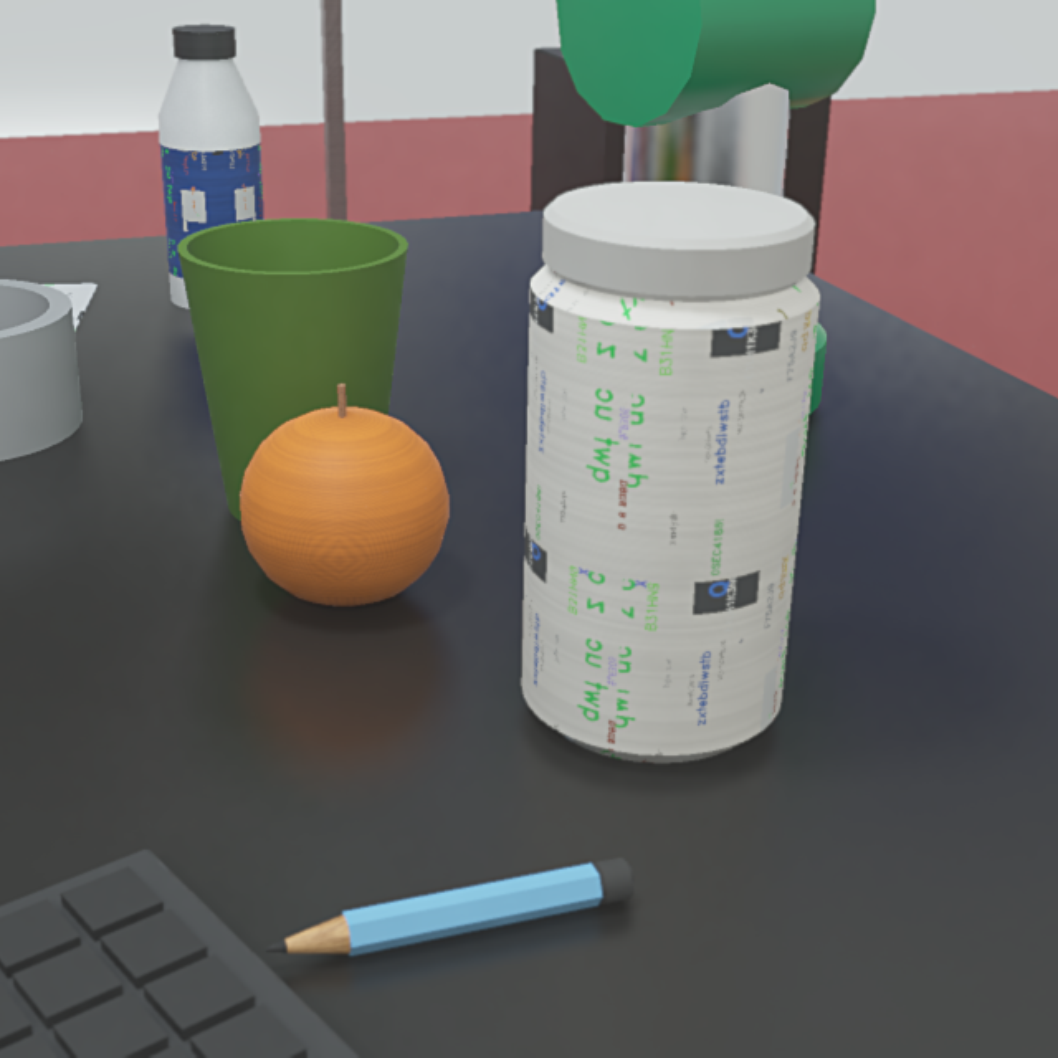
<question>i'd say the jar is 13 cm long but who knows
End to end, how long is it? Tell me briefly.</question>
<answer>Around 15.1 cm, longest side.</answer>
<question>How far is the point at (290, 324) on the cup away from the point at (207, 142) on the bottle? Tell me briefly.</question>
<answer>Roughly 28.8 cm.</answer>
